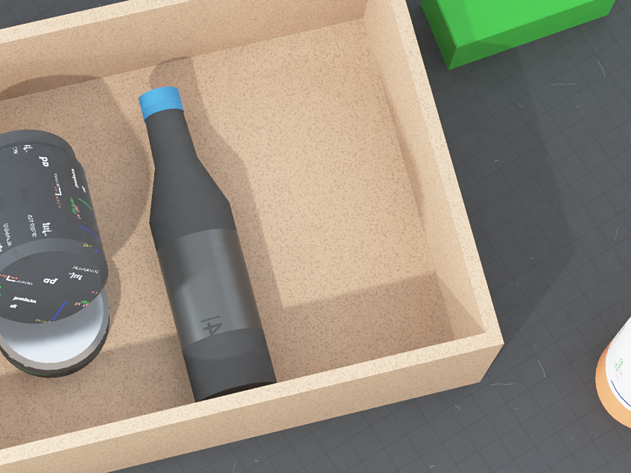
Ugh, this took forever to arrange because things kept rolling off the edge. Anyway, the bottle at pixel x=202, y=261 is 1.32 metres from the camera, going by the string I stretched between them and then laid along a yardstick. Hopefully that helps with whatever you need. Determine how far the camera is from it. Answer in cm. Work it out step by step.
Depth ≈ 132.0 cm (your figure)
So the depth is 132.0 cm.
